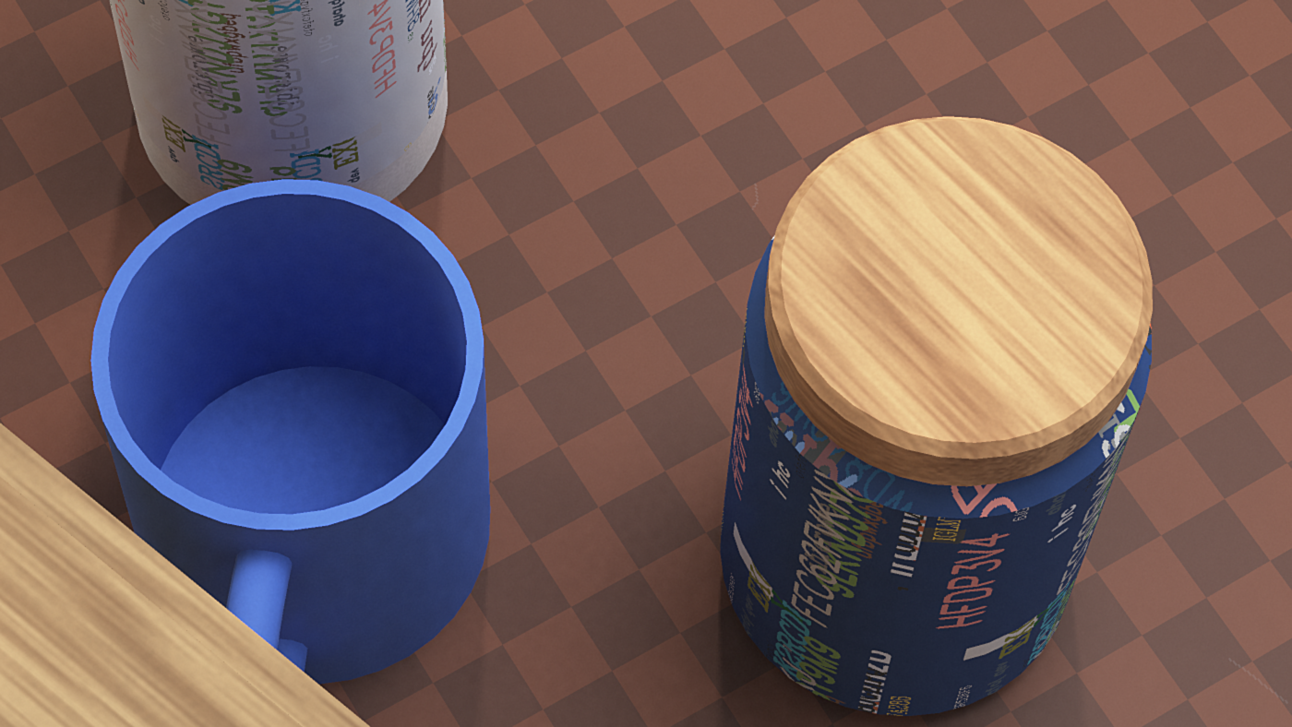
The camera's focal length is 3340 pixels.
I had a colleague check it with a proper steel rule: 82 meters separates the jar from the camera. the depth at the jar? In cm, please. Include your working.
82 meters can't be right, so I'll go by the picture.
Actual size ~ 6.8 cm
Edge pixels: (742, 346), (1110, 483)
Size in the image = sqrt((1110 - 742)**2 + (483 - 346)**2) = 393 px
Depth = focal length * actual size / size in the image = 3340 * 6.8 / 393 = 57.8 cm
